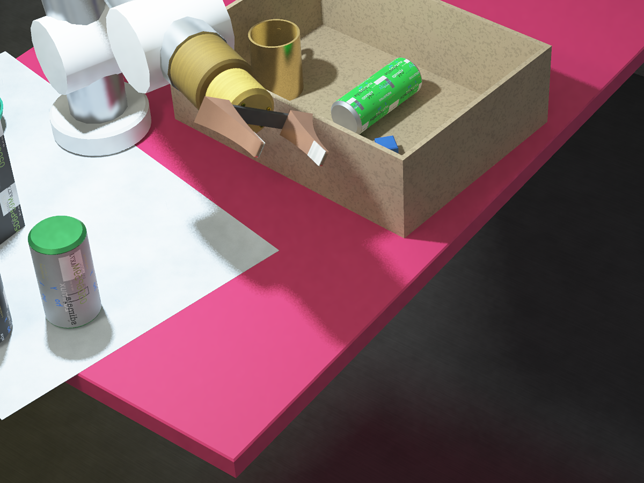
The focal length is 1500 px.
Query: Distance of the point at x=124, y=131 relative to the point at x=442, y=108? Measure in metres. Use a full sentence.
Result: The point at x=442, y=108 and the point at x=124, y=131 are 0.4 meters apart.
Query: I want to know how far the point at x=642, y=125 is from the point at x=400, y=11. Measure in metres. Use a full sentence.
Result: Measured in 3D, the distance from the point at x=642, y=125 to the point at x=400, y=11 is 1.1 meters.
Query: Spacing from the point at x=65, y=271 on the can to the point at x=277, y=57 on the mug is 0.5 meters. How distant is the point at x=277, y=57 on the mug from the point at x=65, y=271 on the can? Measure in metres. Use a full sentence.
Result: Taking depth into account, the point at x=65, y=271 on the can and the point at x=277, y=57 on the mug are 0.5 meters apart.
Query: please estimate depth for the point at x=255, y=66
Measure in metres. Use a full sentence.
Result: Relative to the camera, the point at x=255, y=66 sits at a depth of 2.1 meters.
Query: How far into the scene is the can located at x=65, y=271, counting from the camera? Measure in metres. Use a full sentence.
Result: The can located at x=65, y=271 is at a depth of 1.7 meters.
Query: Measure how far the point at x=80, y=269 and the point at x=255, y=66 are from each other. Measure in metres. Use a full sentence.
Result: A straight line from the point at x=80, y=269 to the point at x=255, y=66 would be 0.5 meters long.
